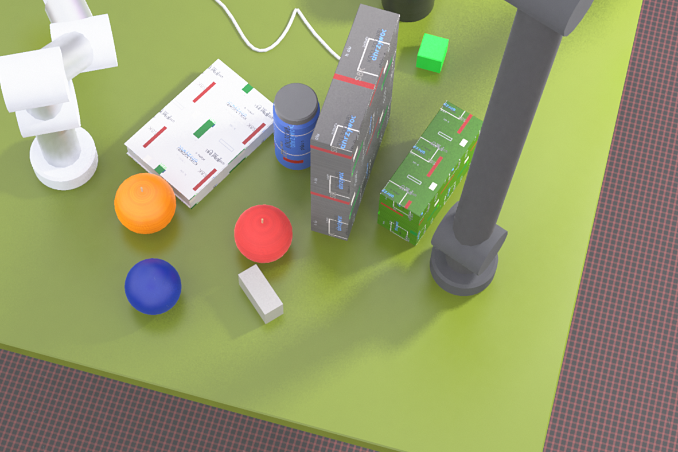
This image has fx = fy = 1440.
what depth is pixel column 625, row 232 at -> 2.78 m
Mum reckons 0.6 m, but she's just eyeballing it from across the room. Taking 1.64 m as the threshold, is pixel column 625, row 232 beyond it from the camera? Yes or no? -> Yes
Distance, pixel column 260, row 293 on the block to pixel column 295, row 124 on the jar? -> 0.23 m
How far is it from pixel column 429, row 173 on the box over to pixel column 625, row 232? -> 0.98 m
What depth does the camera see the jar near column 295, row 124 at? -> 1.89 m
